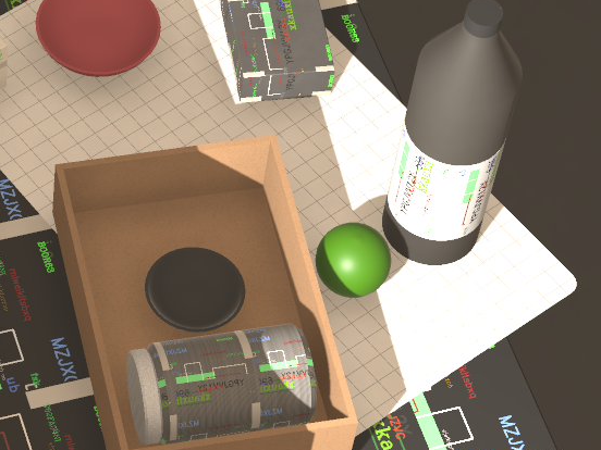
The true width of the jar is 0.3 feet.
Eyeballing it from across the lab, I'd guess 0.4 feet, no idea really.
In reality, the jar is 0.3 feet wide.
